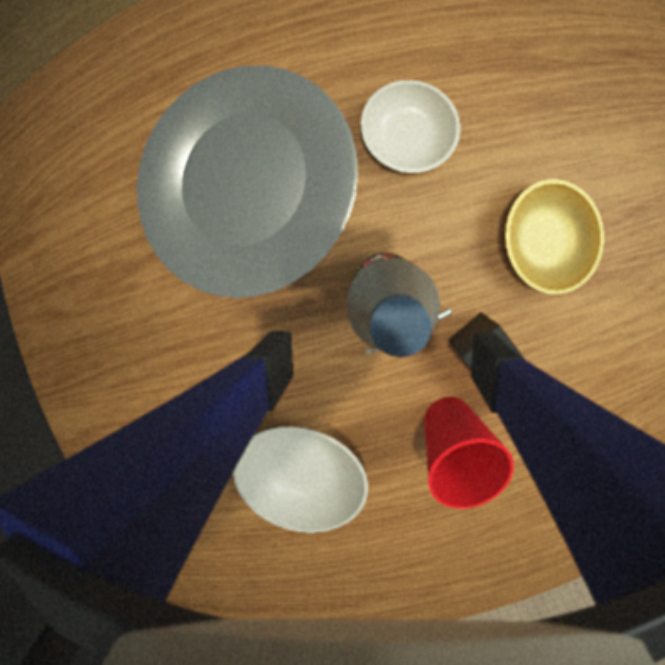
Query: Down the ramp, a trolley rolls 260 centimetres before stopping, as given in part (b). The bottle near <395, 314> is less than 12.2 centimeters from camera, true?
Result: no
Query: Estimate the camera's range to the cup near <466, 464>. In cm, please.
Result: Looks like 33.7 centimeters.
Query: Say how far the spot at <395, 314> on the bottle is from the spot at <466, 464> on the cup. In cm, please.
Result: Estimated: 23.6 centimeters.
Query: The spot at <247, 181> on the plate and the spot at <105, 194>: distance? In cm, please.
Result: ~18.6 centimeters
